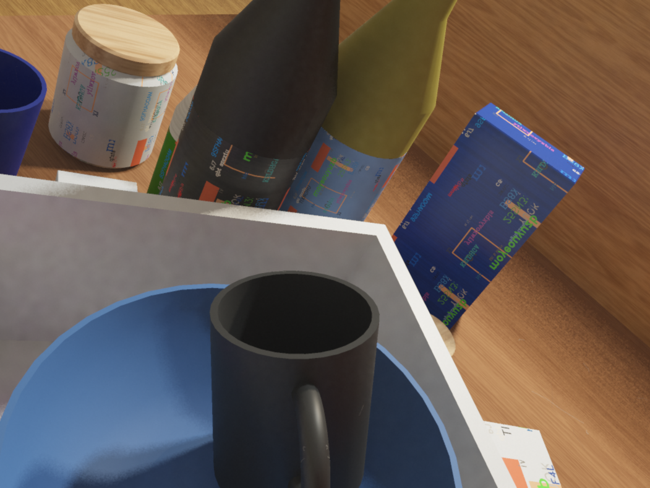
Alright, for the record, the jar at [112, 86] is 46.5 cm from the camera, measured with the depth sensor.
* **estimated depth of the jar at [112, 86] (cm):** 46.5
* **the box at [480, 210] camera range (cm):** 50.3
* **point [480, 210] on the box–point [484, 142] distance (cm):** 5.3
